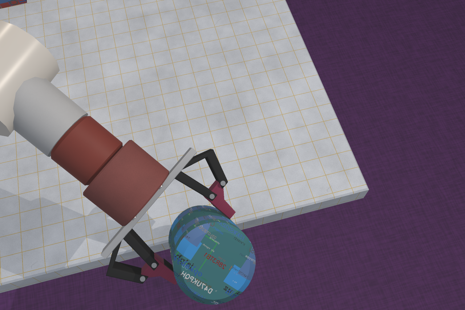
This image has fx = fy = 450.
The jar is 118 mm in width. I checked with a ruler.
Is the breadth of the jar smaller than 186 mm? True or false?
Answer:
true
